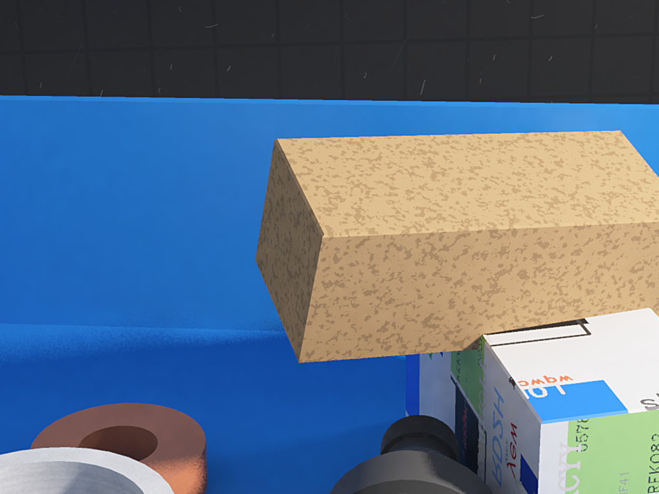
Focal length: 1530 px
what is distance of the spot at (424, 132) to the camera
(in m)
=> 0.706
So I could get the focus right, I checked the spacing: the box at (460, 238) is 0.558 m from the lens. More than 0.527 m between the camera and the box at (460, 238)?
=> Yep.
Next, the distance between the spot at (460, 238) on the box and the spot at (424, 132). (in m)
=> 0.216
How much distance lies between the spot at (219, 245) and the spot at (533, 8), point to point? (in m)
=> 0.492
